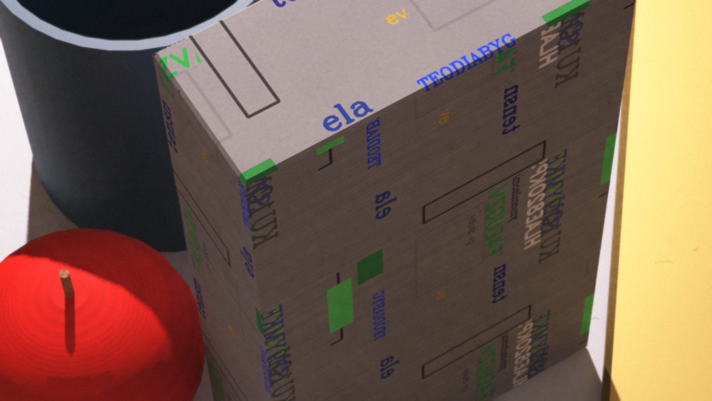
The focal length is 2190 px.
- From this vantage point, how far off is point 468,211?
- ~500 mm
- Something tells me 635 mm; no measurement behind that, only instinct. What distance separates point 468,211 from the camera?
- ~500 mm
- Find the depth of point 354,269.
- ~490 mm
